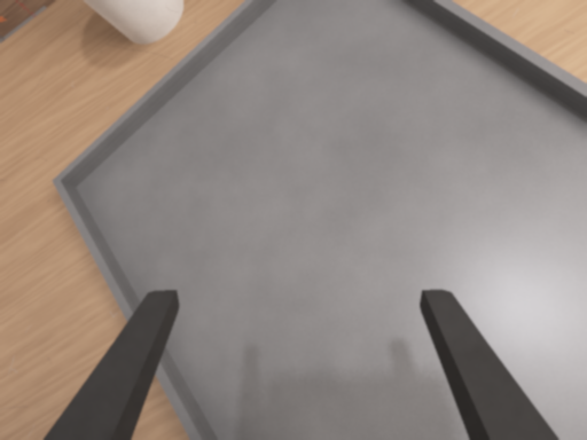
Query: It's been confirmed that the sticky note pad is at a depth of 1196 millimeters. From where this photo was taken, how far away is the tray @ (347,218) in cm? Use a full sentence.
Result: The depth at the tray @ (347,218) is 19.4cm.
